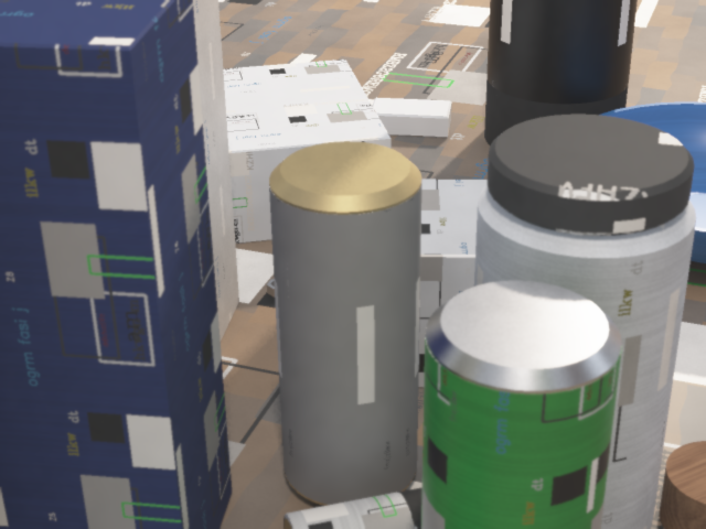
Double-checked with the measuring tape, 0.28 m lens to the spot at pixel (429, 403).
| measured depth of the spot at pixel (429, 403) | 0.28 m. |
